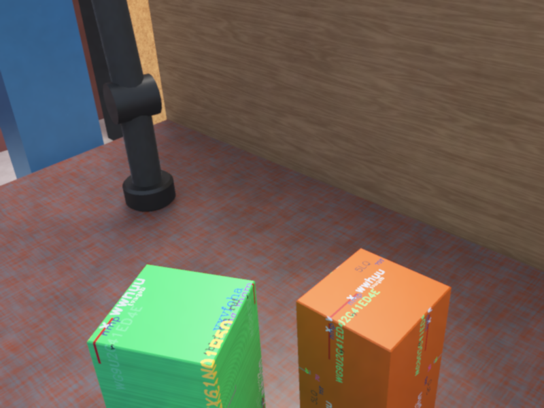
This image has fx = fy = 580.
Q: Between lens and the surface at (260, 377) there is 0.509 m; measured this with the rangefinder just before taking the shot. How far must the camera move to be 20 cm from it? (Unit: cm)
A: 30.9 cm.
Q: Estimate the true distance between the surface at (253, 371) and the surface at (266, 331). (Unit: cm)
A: 30.8 cm.
